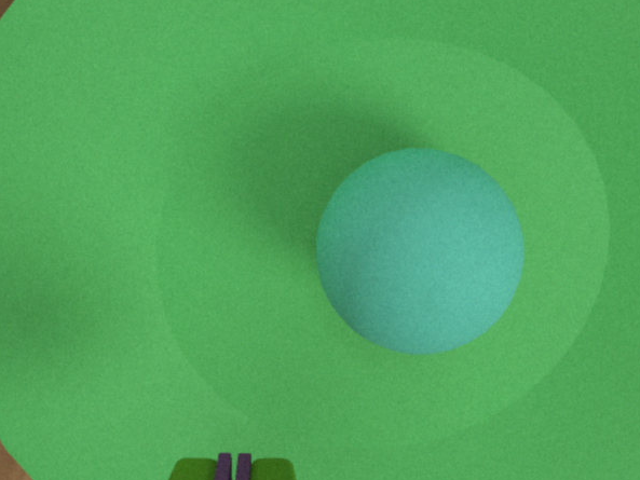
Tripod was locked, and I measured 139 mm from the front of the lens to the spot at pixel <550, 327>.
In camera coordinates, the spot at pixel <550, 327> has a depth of 139 mm.
